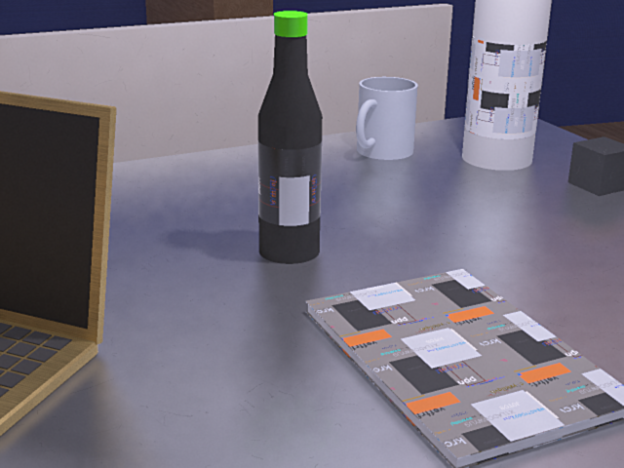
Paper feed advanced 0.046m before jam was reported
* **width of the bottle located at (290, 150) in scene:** 0.057m.
